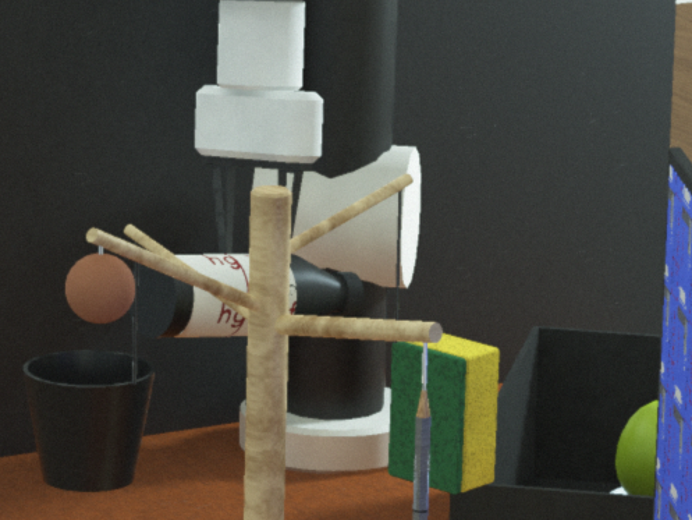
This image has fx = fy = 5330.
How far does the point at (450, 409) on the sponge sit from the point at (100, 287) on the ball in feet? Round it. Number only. 1
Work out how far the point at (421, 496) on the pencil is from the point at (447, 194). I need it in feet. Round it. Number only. 3
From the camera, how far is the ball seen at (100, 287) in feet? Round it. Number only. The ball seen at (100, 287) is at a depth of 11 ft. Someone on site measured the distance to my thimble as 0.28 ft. 11
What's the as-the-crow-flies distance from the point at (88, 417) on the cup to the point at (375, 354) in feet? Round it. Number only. 2
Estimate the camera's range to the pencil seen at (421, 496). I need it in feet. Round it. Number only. 11
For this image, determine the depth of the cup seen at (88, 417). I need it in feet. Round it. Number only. 12
